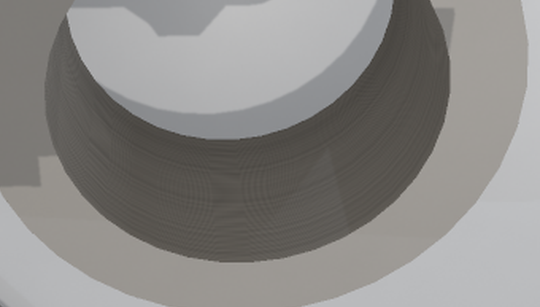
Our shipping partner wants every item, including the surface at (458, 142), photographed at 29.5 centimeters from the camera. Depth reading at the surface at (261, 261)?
20.3 centimeters.
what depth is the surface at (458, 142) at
19.2 centimeters.
